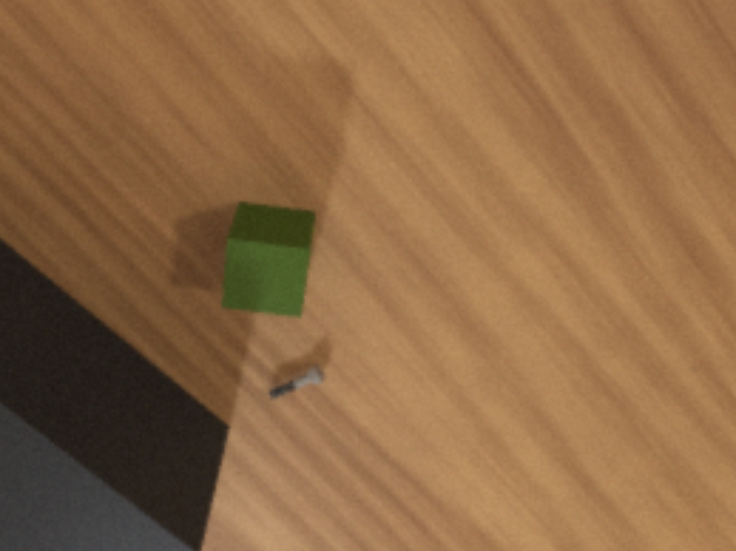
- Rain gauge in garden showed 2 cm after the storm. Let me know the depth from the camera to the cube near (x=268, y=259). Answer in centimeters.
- It's 38.6 cm away.
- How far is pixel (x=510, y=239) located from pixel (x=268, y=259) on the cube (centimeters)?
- The distance is about 8.9 cm.
